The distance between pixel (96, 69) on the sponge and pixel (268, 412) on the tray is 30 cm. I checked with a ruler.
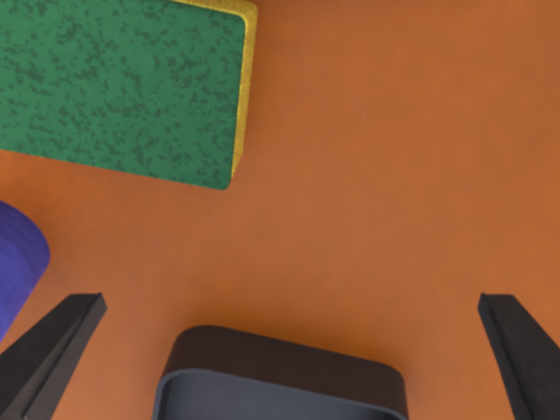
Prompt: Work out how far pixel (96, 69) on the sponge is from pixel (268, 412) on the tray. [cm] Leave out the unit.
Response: 30

